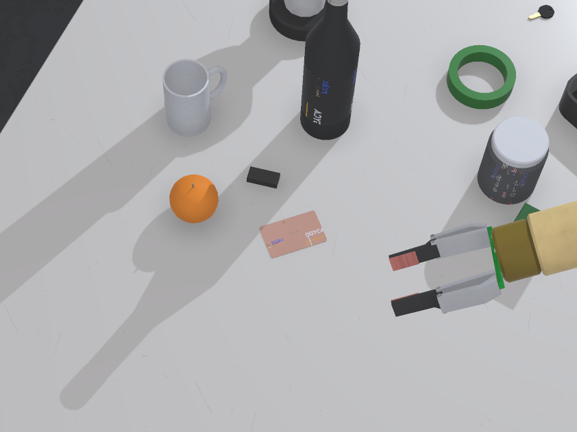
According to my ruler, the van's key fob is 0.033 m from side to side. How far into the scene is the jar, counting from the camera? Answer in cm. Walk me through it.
Actual size ≈ 8.3 cm
Edge pixels: (484, 150), (541, 169)
Size in pixels = √((541 - 484)² + (169 - 150)²) = 60 px
Focal length ≈ 1230 px
Depth = focal length × actual size / size in pixels = 1230 × 8.3 / 60 = 170.2 cm
